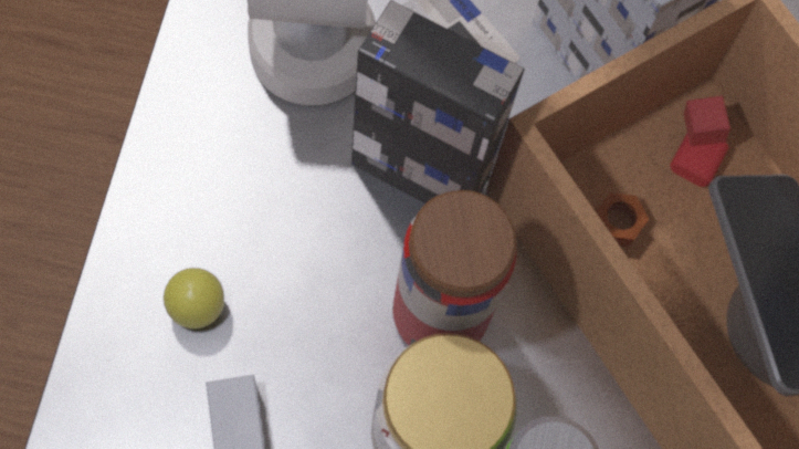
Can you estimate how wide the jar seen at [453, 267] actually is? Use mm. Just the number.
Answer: 63
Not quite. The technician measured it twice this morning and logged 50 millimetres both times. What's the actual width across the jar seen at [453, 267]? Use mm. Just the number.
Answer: 50
